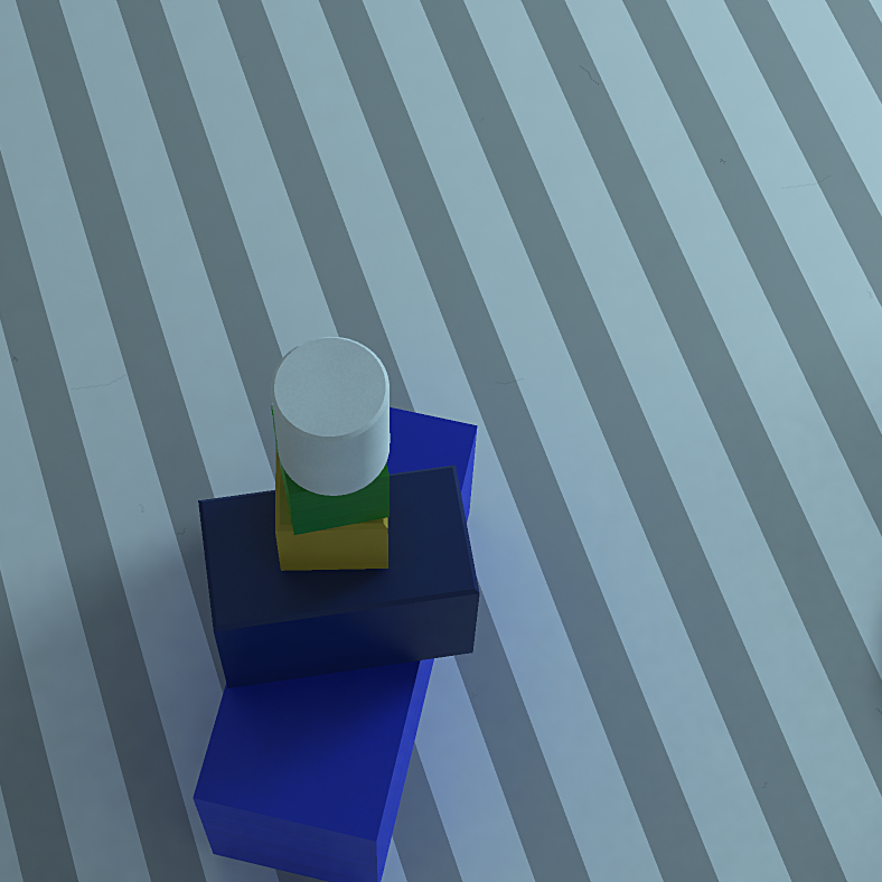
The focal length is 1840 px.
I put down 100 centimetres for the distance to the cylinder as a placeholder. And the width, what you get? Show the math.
Depth: about 50.3 cm
Endpoints: (274, 416), (388, 416)
Size in pixels = 388 - 274 = 114 px
Real size = depth * size in pixels / focal length = 50.3 * 114 / 1840 = 3.1 cm
